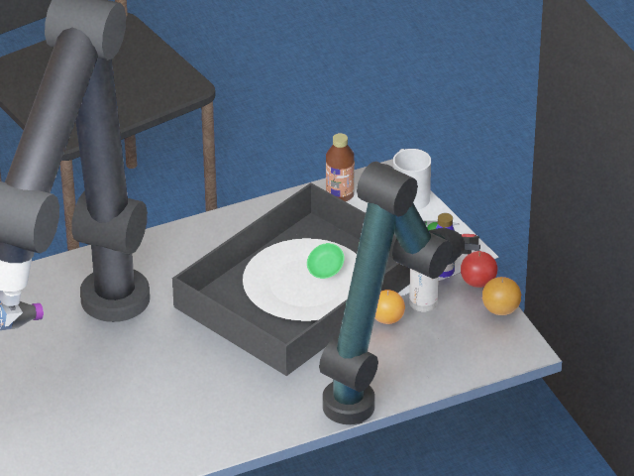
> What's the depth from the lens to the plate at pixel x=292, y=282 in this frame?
about 16.4 ft
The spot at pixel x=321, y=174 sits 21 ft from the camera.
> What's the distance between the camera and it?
21 ft
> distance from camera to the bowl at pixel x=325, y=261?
about 16.5 ft
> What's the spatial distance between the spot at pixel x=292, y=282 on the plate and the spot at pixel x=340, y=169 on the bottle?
about 0.9 ft
